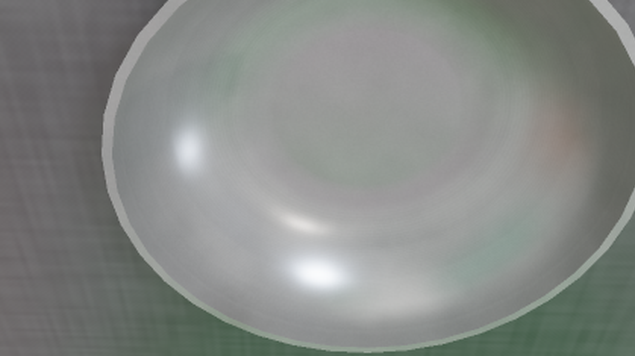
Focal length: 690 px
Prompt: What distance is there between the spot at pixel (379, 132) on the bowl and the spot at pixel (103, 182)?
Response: 0.107 meters or so.

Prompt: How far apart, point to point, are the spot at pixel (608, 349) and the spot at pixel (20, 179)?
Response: It comes to 0.27 meters.

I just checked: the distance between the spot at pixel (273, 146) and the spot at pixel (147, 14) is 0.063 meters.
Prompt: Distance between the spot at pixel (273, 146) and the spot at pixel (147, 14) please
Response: It comes to 0.063 meters.

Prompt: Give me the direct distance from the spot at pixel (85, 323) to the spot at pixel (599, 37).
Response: I get 0.249 meters.

